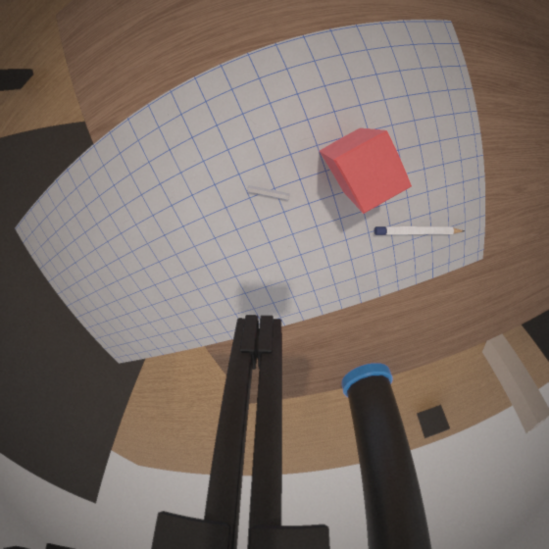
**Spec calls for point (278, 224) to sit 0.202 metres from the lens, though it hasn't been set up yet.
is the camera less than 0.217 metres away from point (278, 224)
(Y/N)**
N.

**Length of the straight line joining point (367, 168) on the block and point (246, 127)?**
0.115 metres.

